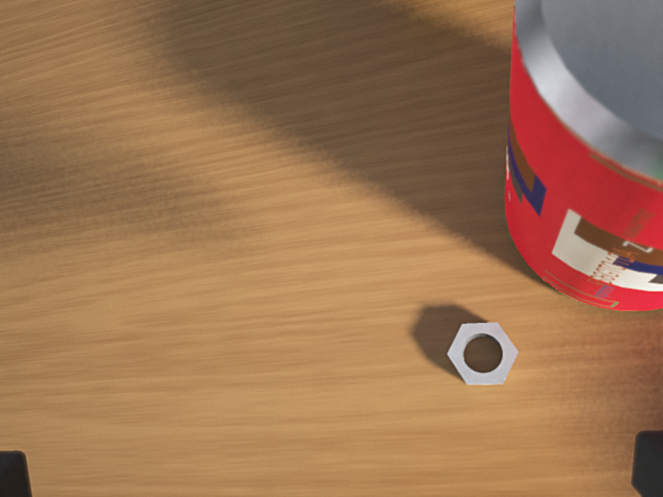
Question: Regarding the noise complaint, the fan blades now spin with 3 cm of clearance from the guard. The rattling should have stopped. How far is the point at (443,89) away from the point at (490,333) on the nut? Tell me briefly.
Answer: Roughly 9.8 cm in a straight line.

